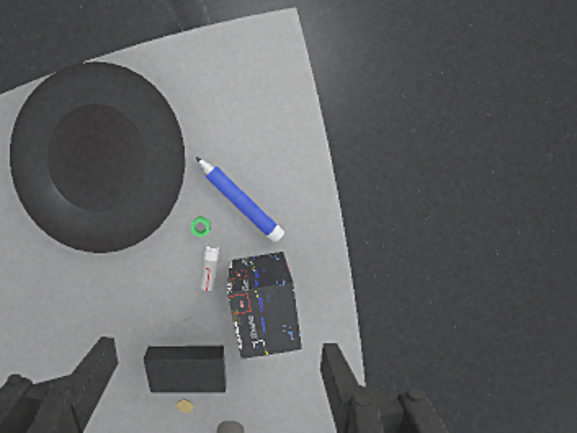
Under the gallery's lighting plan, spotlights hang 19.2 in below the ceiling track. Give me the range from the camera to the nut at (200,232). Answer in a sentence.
Its depth is about 15.7 in.
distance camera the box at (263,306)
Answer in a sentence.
The depth is 13.5 in.
